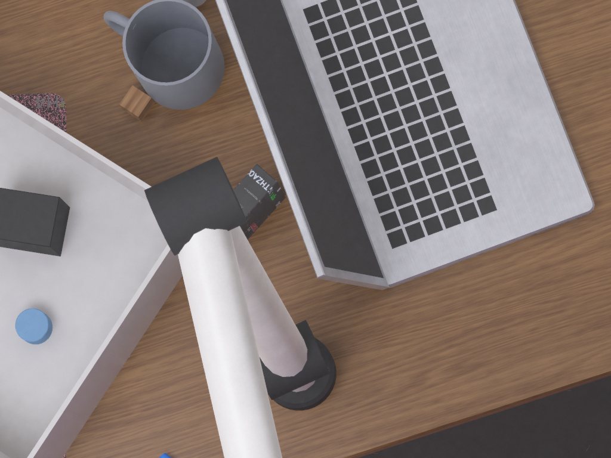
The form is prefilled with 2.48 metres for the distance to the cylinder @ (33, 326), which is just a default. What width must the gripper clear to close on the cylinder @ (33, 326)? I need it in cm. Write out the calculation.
Depth ≈ 245.8 cm
Endpoints: (18, 316), (49, 336)
Apparent span = √((49 − 18)² + (336 − 316)²) = 37 px
Focal length ≈ 2470 px
Real span = depth × apparent span ÷ focal length = 245.8 × 37 ÷ 2470 = 3.7 cm
